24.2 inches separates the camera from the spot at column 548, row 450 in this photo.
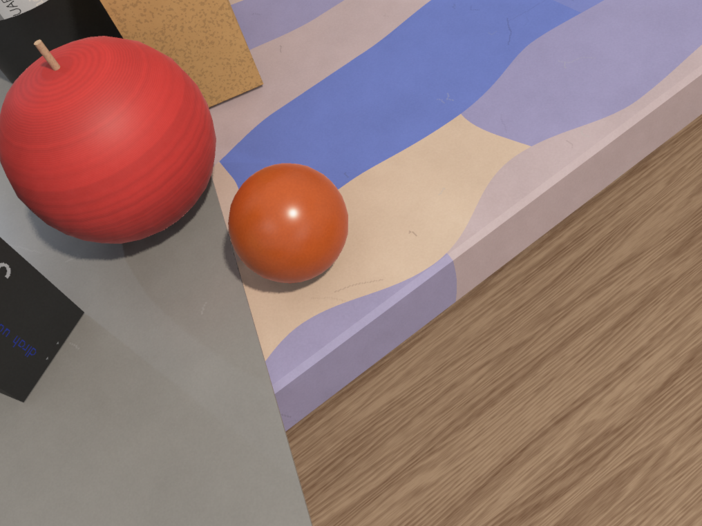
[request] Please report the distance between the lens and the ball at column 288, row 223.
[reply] 6 inches
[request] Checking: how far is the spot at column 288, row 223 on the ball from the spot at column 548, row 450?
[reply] 21 inches
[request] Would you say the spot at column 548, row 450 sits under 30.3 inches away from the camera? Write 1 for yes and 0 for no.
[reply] 1
